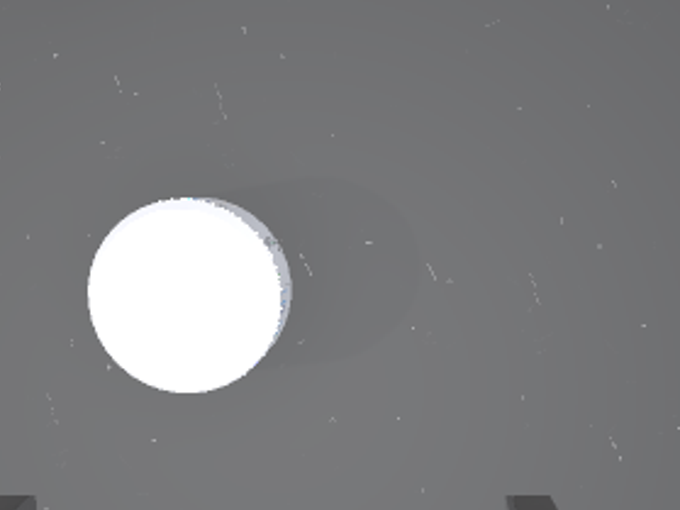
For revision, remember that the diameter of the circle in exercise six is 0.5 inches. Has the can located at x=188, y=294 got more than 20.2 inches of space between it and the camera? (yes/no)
No.
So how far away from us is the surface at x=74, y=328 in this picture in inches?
15.7 inches.
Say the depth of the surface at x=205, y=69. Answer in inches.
15 inches.
